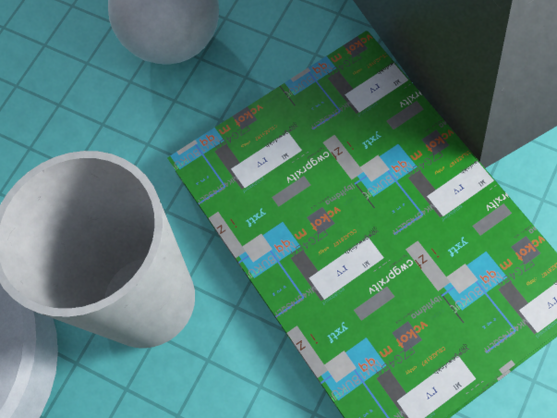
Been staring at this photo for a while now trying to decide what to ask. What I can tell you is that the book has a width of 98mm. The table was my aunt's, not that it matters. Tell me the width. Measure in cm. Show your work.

Physical size ≈ 9.8 cm, as given
There's nothing to calculate: the width is 9.8 cm.
